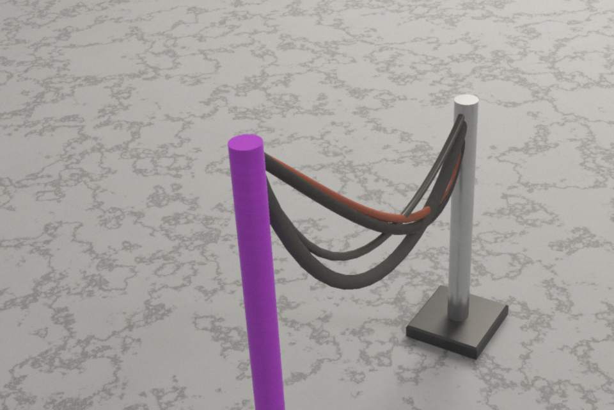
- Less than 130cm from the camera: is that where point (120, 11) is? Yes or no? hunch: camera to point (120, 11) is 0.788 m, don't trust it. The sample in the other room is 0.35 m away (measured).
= No.
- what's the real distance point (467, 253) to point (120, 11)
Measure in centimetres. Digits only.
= 111.6
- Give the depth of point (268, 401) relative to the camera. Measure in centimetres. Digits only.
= 63
